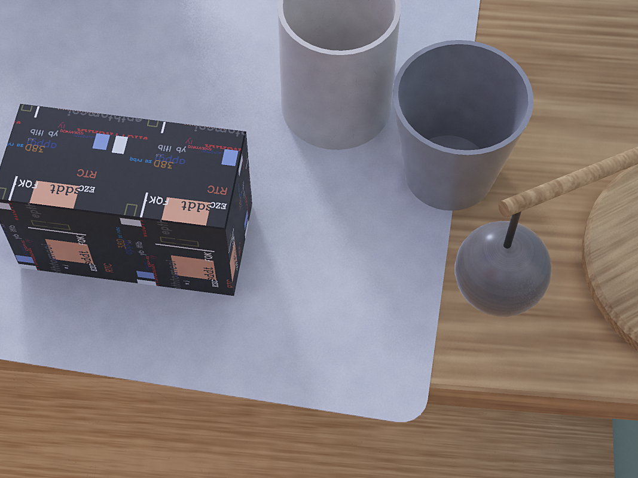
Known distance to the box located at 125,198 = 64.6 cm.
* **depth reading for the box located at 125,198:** 64.6 cm
